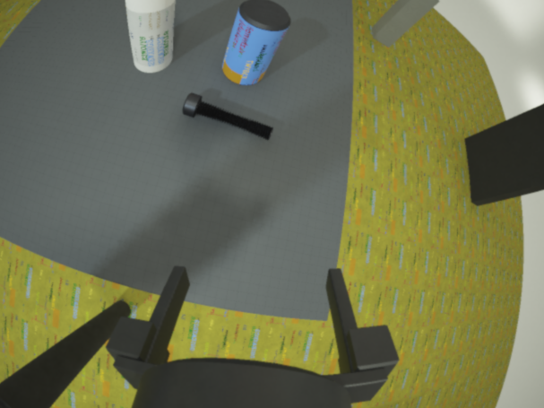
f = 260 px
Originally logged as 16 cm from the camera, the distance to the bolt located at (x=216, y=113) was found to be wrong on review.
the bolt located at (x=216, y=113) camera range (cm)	31
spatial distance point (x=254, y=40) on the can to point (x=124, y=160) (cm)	22
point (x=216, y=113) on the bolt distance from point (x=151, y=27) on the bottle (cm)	14
